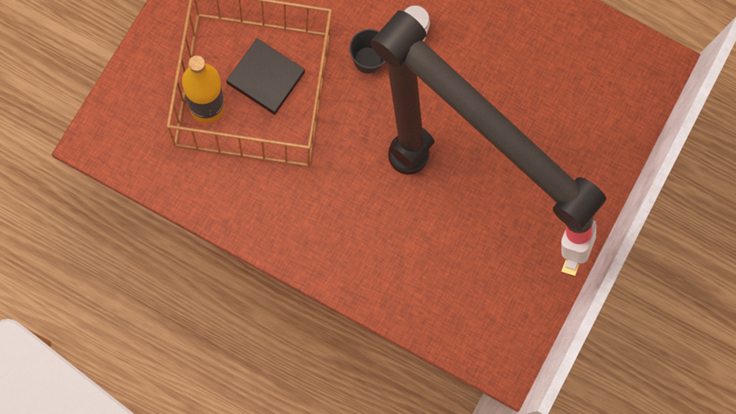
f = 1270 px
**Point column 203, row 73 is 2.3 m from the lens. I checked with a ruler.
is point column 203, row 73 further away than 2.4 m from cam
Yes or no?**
No.

